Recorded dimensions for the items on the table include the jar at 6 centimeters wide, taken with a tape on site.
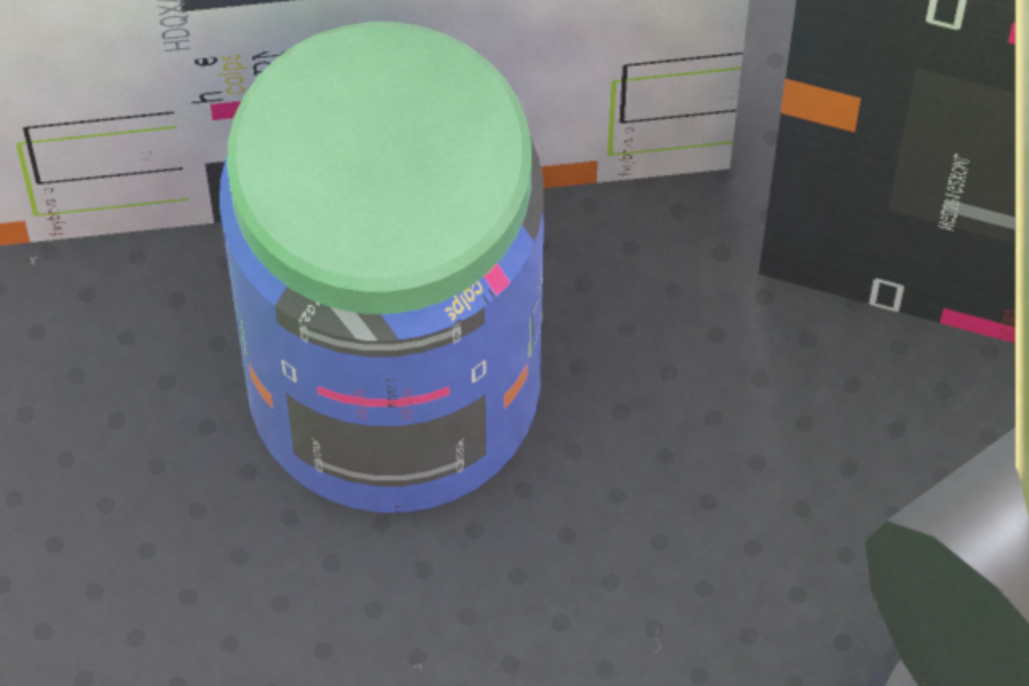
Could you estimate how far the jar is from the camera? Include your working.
True size ≈ 6.0 cm (as stated)
Opposite edges: (230, 267), (541, 267)
Size in the image = 541 - 230 = 311 px
Focal length ≈ 3790 px
Distance from the camera = focal length * true size / size in the image = 3790 * 6.0 / 311 = 73.1 cm
